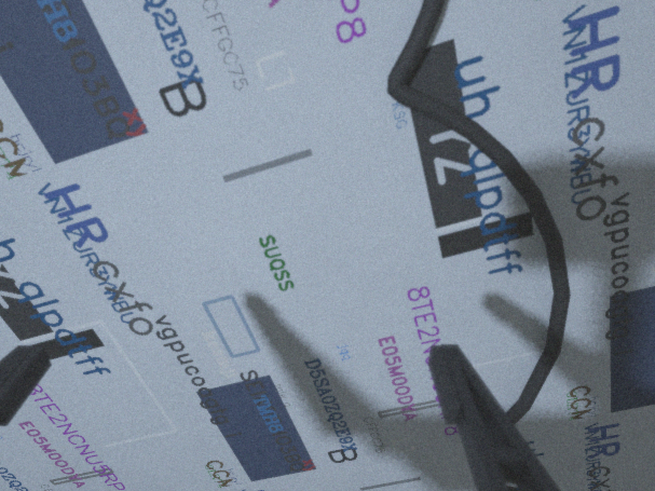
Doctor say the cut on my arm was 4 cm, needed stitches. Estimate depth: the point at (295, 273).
19 cm
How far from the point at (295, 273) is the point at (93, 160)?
9 cm
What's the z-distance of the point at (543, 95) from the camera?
15 cm
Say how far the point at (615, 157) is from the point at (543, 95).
4 cm
